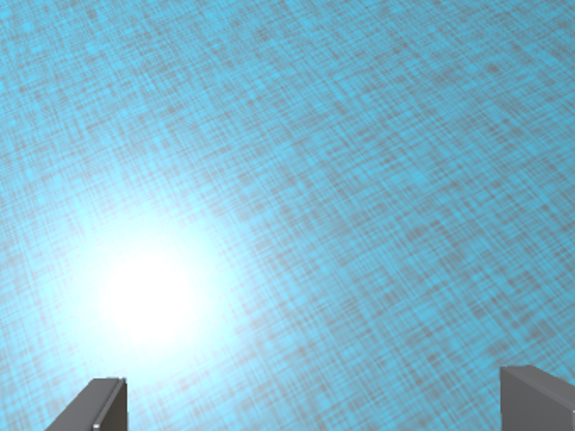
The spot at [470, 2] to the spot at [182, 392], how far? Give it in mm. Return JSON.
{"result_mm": 263}
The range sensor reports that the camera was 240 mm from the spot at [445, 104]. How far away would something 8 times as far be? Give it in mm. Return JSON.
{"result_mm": 1920}
